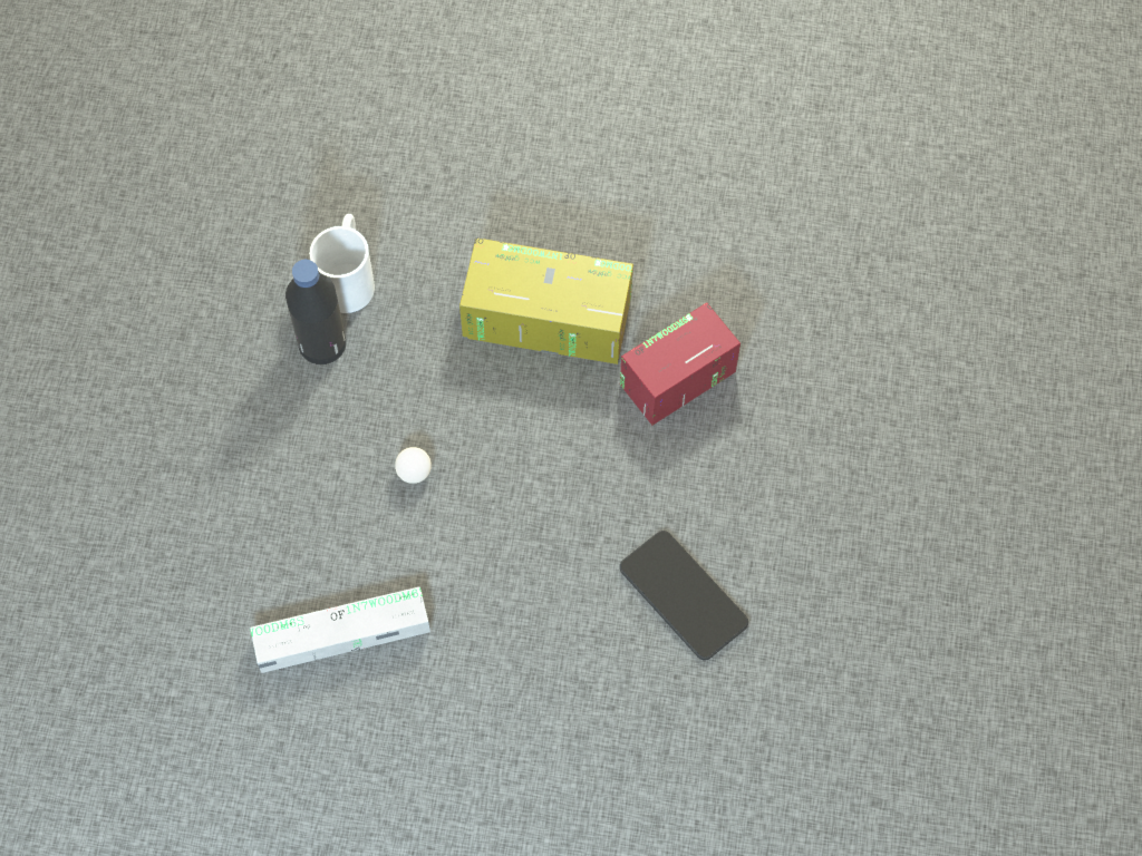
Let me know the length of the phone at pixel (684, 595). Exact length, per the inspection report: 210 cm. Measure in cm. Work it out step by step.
210 cm can't be right, so I'll go by the picture.
Distance ≈ 235.9 cm
Edge pixels: (639, 546), (728, 643)
Size in pixels = √((728 − 639)² + (643 − 546)²) = 132 px
Focal length ≈ 2030 px
Real size = distance × size in pixels / focal length = 235.9 × 132 / 2030 = 15.3 cm
